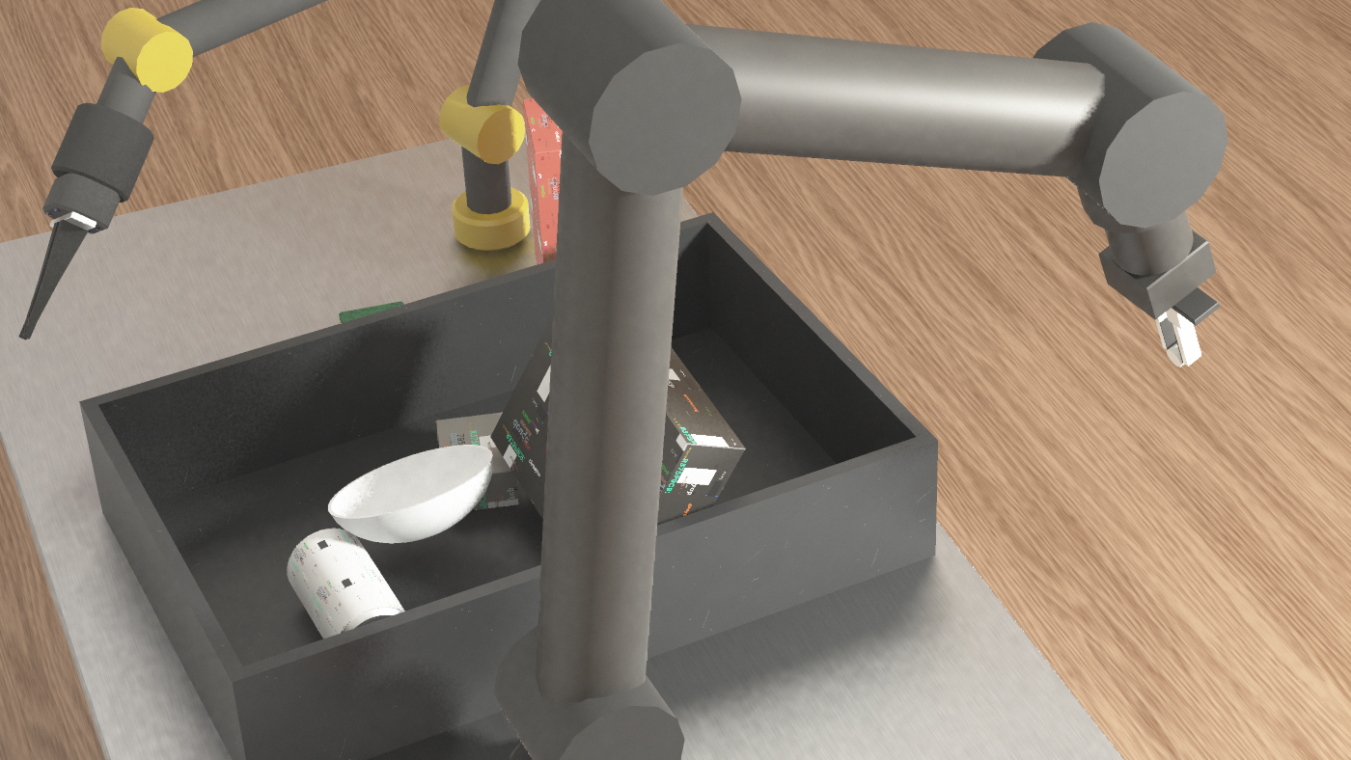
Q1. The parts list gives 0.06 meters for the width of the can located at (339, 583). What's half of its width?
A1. That would be 0.03 meters.

